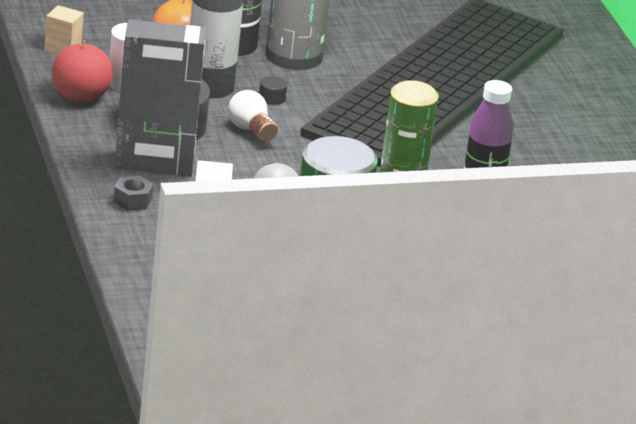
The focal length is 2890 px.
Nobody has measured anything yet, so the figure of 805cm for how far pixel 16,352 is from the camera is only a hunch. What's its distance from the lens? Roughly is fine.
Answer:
404cm
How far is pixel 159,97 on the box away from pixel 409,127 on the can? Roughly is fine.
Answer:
28cm
